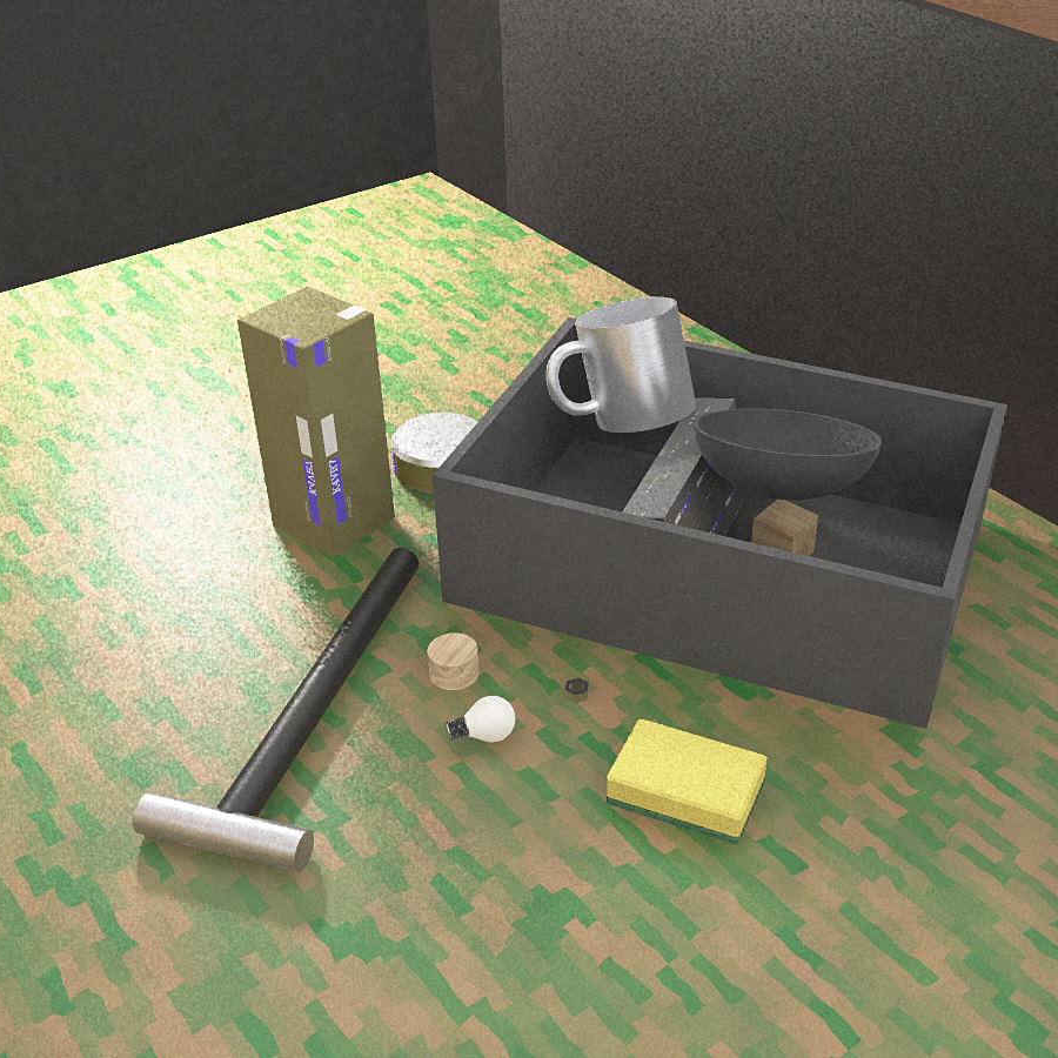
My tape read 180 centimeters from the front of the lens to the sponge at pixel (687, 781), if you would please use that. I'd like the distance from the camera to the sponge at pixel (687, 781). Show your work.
Depth ≈ 180.0 cm (given)
There's nothing to calculate: the depth is 180.0 cm.
